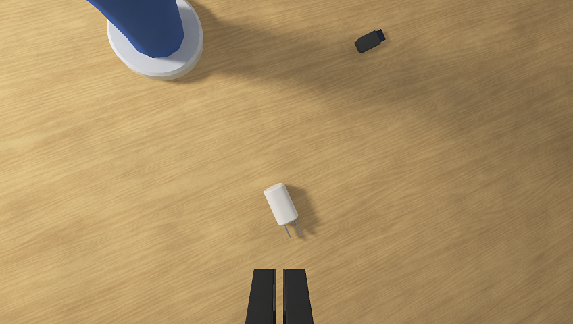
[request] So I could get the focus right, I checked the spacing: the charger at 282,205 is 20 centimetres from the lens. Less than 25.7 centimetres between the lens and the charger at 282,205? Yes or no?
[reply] yes
